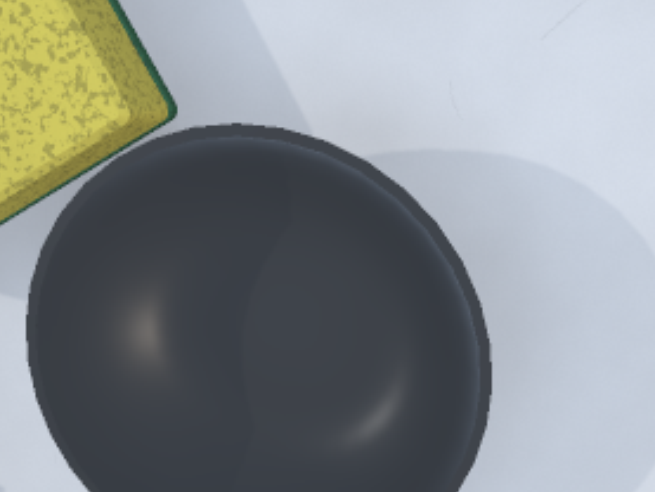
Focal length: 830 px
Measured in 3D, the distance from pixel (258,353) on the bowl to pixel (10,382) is 90 mm.
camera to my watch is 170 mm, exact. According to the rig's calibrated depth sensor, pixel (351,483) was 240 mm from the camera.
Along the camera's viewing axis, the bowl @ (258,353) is 252 mm out.
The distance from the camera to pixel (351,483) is 240 mm.
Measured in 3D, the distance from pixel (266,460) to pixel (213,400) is 25 mm.
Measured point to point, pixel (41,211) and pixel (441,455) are 141 mm apart.
